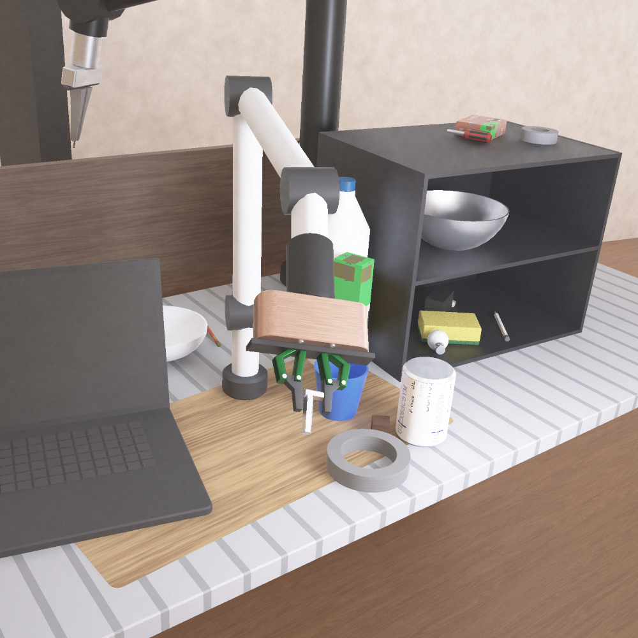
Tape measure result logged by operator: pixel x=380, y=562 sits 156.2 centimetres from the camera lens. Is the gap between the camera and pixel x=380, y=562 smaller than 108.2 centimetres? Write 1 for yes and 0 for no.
0

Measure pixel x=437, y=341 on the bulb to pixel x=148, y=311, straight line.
It comes to 36.9 centimetres.

